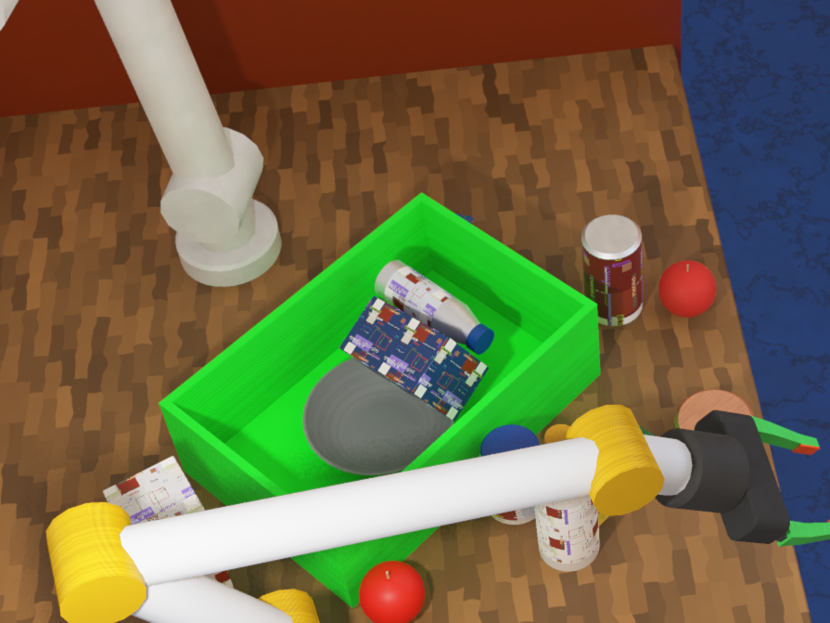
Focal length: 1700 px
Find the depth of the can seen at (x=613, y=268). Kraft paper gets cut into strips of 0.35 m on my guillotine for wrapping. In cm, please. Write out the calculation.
Actual size ≈ 13.2 cm
Edges: (610, 214), (614, 326)
Apparent size = √((614 − 610)² + (326 − 214)²) = 112 px
Depth = focal length × actual size / apparent size = 1700 × 13.2 / 112 = 200.4 cm
